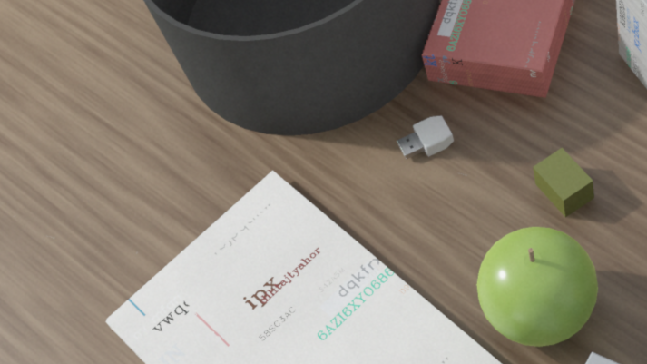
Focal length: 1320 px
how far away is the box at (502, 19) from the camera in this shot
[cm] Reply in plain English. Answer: Estimated at 75.9cm.
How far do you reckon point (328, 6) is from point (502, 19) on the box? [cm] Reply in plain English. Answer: ~12cm
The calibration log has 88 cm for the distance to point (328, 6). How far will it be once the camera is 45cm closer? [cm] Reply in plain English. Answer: That comes to 43cm.
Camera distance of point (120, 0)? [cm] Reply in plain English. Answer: The camera is 93cm from point (120, 0).
